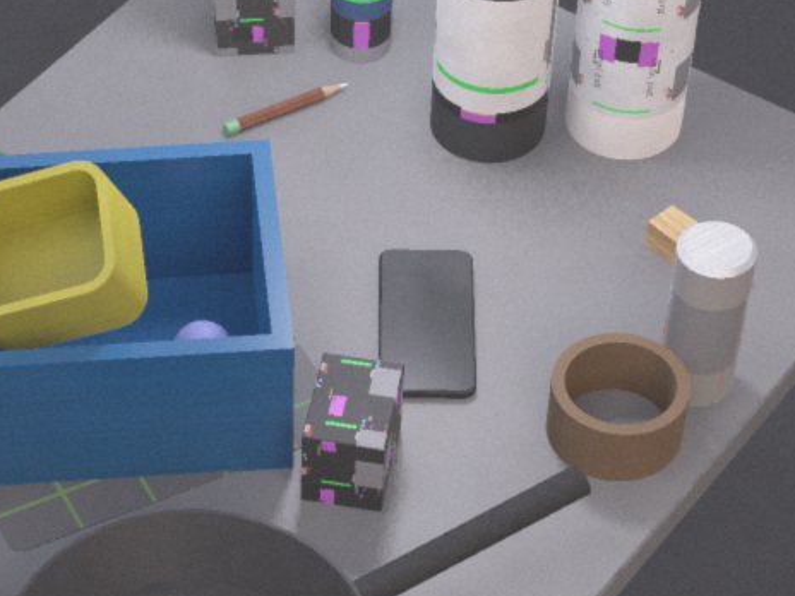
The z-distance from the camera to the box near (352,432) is 1.8 m.
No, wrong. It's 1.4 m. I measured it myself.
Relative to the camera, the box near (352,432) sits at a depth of 1.4 m.
